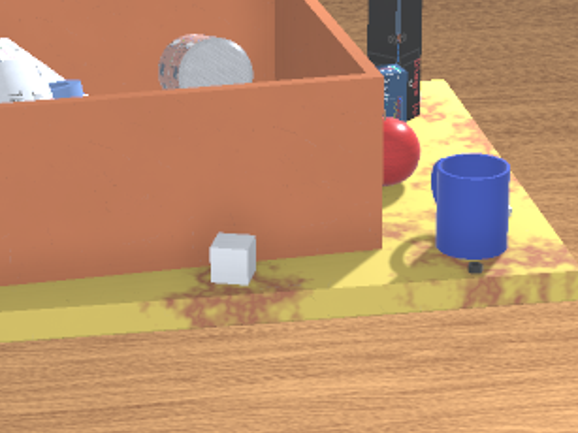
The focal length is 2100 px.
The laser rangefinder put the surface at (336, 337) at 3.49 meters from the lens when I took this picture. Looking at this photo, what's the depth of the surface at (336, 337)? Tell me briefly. I'll go with the given 3.49 meters.
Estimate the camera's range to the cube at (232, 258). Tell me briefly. The depth is 1.89 meters.
